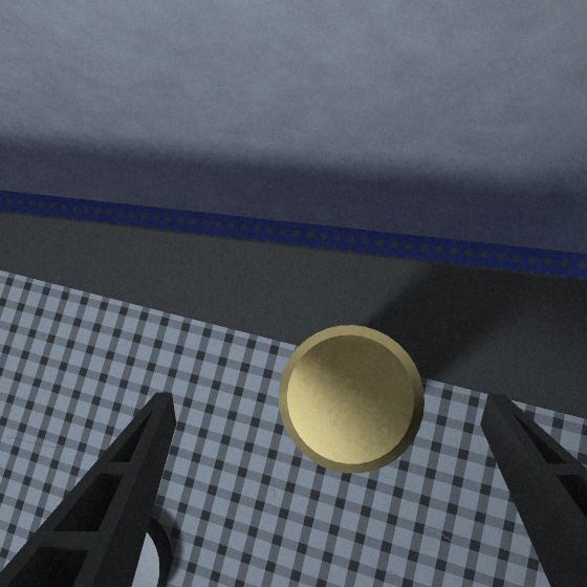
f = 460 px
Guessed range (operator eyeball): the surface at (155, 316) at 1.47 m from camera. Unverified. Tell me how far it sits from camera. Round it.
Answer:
0.32 m
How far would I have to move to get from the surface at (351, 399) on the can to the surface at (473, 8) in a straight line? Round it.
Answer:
0.46 m
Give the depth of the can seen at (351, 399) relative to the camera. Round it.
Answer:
0.16 m
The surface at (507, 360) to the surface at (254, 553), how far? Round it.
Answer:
0.2 m
